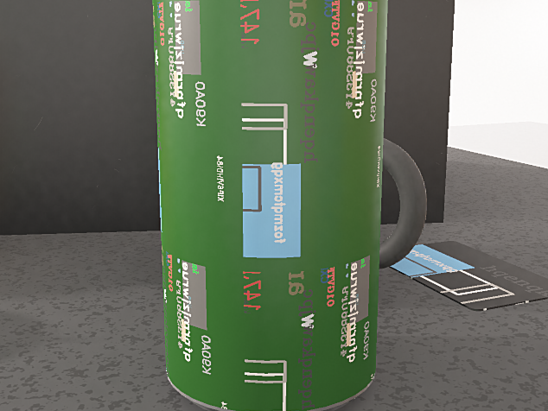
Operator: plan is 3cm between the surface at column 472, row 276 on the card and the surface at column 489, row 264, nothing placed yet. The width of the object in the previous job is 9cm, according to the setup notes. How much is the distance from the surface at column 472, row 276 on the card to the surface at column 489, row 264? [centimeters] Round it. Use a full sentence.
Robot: The straight-line distance between the surface at column 472, row 276 on the card and the surface at column 489, row 264 is 2cm.
